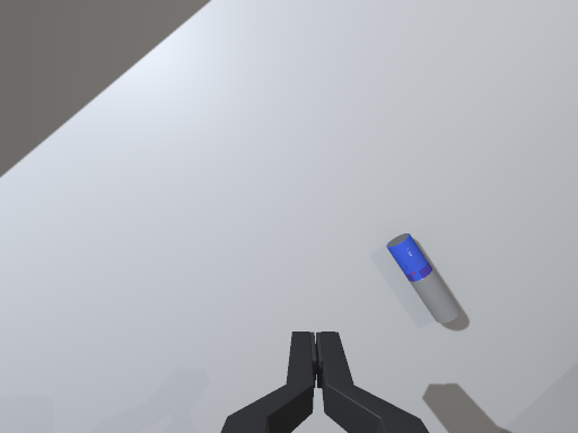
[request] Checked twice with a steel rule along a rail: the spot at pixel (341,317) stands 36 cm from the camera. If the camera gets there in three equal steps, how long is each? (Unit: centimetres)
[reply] 12
